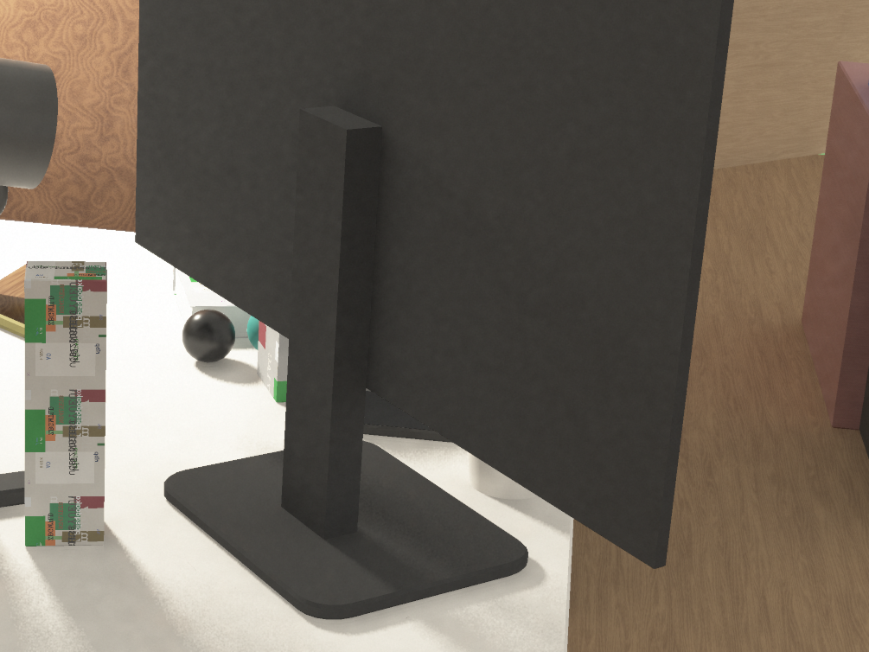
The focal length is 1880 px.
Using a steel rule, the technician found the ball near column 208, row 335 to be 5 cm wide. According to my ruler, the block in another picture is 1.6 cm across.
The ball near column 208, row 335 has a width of 5 cm.
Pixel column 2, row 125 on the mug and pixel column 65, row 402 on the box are 26 cm apart.
